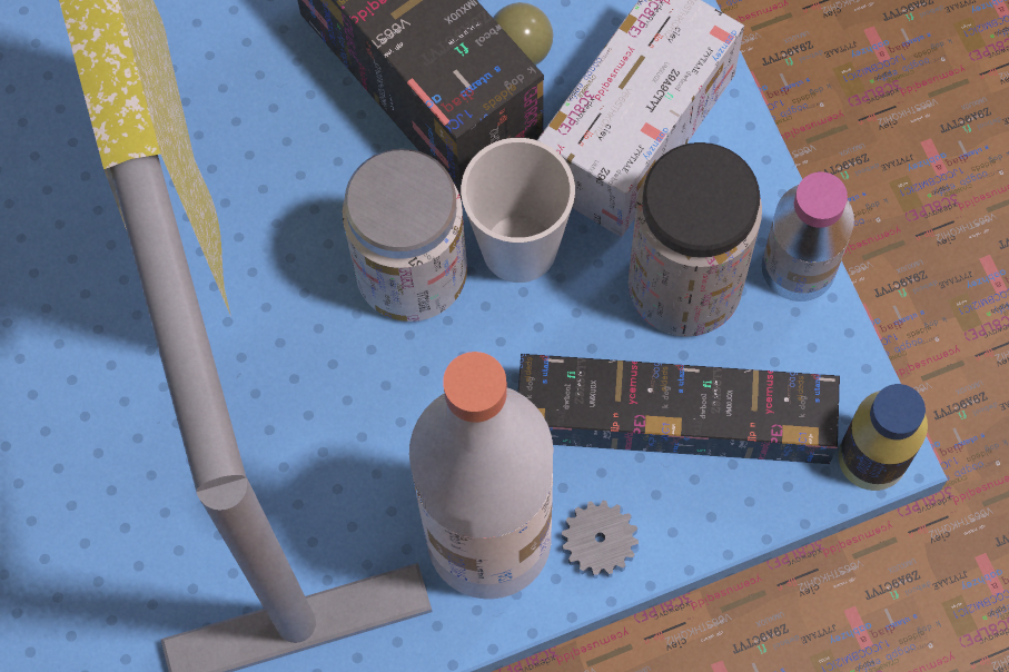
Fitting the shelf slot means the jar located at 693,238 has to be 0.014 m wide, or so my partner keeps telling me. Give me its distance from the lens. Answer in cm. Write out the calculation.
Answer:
Actual span ≈ 6.9 cm
Edge pixels: (634, 224), (750, 253)
Span in pixels = √((750 - 634)² + (253 - 224)²) = 120 px
Focal length ≈ 2070 px
Distance = focal length · actual span / span in pixels = 2070 · 6.9 / 120 = 119.0 cm
